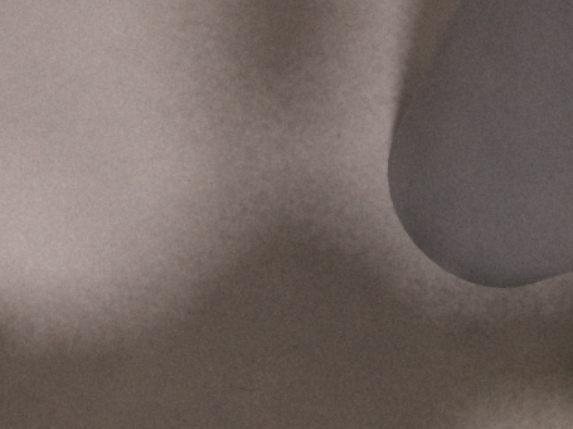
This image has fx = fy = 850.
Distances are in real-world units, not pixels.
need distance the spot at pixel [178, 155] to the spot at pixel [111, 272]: 2.7 cm
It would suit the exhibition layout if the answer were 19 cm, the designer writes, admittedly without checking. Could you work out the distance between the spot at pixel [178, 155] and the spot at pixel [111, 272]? 2.7 cm
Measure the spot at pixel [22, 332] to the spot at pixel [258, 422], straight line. 4.5 cm
